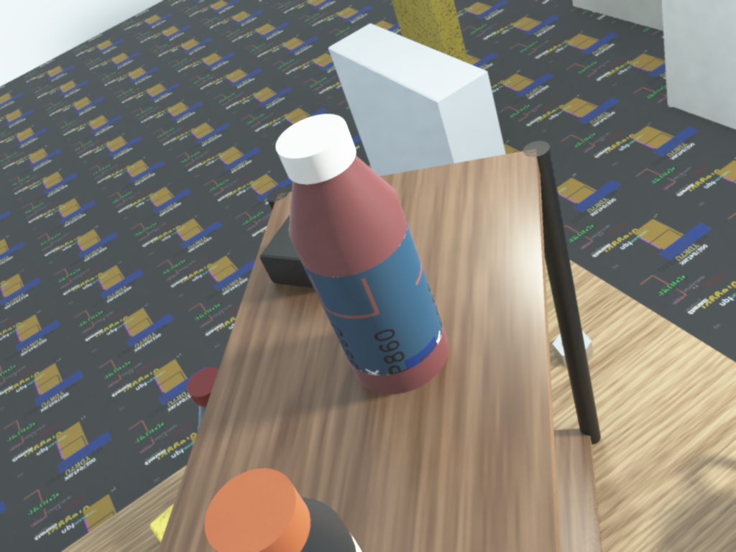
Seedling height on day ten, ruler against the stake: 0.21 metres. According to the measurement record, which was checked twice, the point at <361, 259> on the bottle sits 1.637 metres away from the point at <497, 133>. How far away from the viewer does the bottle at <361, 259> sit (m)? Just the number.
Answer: 0.328
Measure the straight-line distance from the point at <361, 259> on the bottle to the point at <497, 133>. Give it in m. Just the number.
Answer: 1.637
